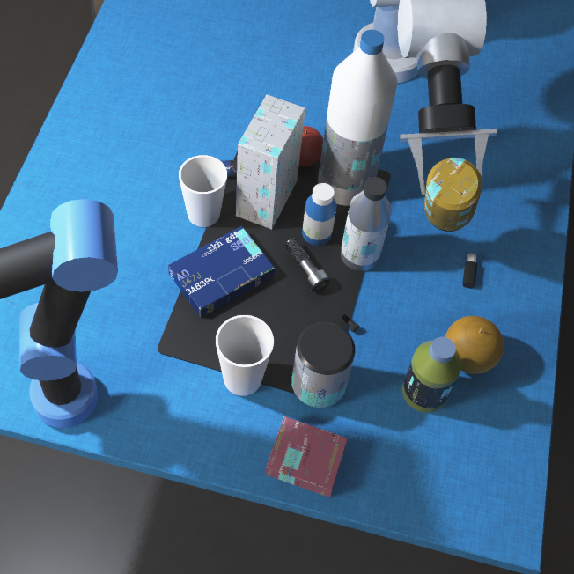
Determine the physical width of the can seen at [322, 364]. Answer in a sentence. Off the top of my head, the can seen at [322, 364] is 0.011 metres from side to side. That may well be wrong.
Edge to edge, the can seen at [322, 364] spans 0.072 metres.
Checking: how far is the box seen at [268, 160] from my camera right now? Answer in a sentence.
Seen from the camera, the box seen at [268, 160] lies at a depth of 1.307 metres.
